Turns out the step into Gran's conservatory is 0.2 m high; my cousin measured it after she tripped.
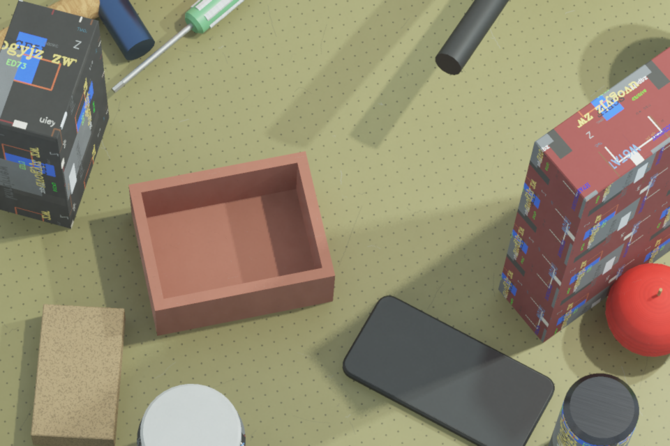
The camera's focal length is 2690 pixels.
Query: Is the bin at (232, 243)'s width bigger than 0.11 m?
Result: Yes
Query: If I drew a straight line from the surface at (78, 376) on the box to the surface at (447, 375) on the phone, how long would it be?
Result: 0.27 m
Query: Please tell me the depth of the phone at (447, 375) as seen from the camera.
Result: 2 m
